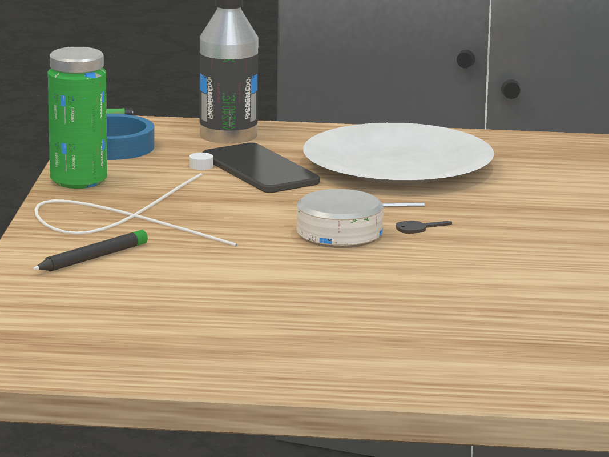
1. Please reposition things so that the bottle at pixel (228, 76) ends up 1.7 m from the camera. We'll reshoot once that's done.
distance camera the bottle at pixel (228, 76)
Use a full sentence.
Seen from the camera, the bottle at pixel (228, 76) lies at a depth of 2.64 m.
